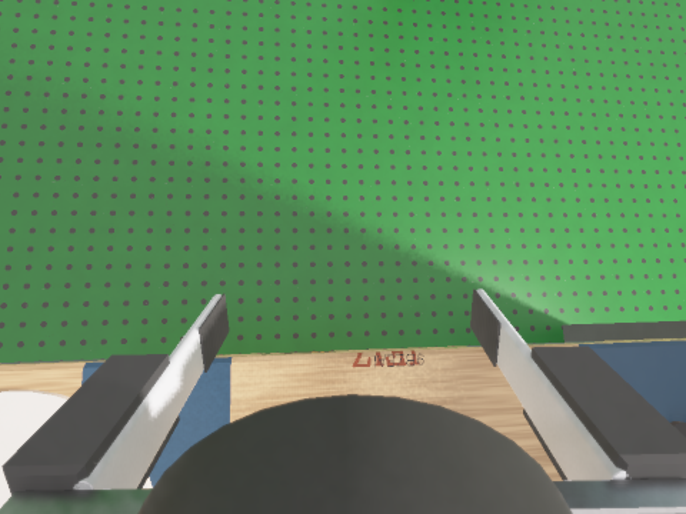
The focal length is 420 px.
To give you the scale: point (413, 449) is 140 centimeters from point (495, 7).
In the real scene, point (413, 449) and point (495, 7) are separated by 140 centimeters, point to point.
